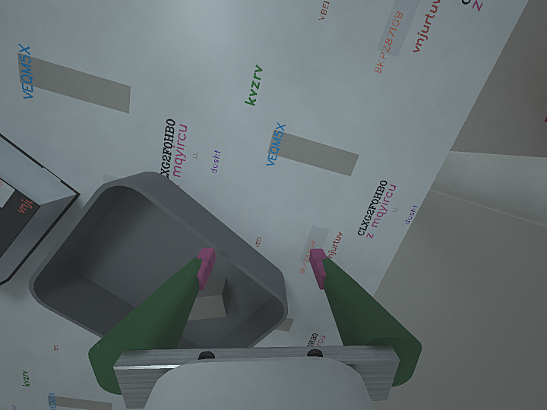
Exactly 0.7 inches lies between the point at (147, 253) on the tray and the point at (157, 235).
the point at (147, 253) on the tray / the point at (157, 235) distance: 0.7 inches
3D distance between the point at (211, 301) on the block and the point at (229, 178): 3.5 inches
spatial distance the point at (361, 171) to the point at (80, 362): 12 inches
